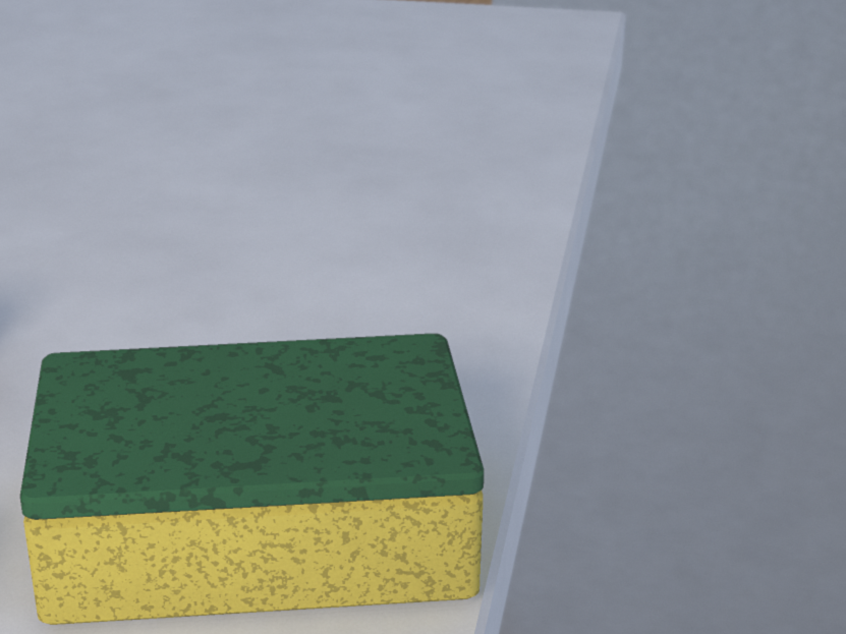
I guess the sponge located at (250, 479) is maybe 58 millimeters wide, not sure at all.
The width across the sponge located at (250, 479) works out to 104 millimeters.
